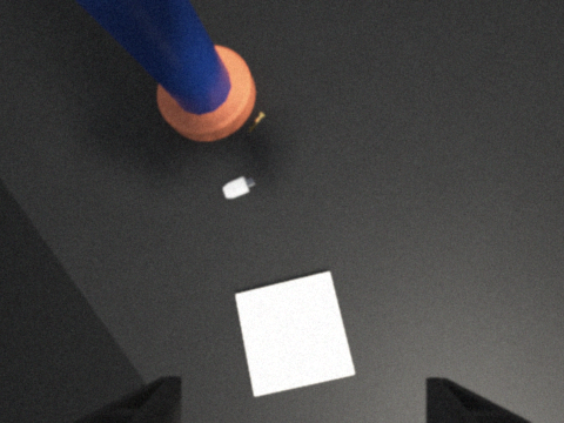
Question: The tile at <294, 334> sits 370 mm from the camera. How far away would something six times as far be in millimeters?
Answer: 2220 mm

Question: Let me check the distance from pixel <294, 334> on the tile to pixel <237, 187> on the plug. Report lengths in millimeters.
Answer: ~150 mm

